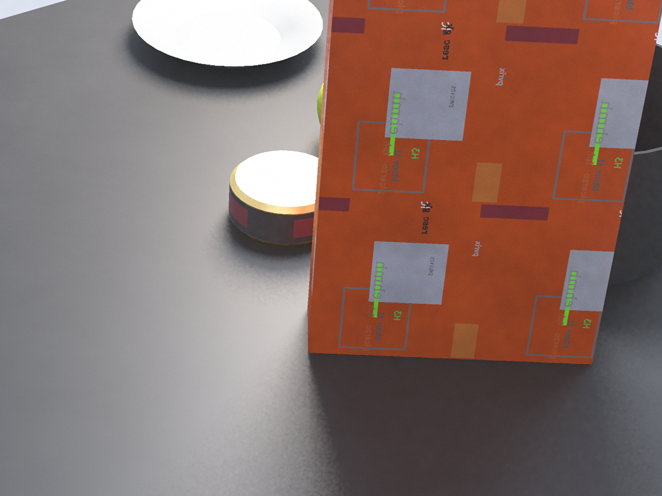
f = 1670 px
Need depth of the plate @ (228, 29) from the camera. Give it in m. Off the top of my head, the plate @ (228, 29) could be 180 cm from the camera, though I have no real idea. 1.502
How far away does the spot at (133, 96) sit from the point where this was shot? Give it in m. 1.404
